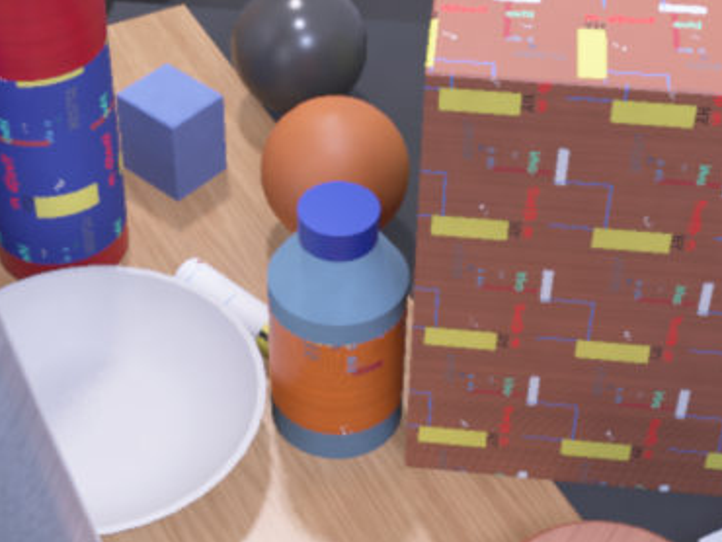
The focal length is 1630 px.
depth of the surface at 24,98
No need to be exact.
64 cm
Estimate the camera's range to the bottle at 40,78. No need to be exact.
64 cm
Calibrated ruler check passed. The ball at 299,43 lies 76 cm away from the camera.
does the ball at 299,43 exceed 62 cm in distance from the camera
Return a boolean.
true
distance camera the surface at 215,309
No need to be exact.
67 cm
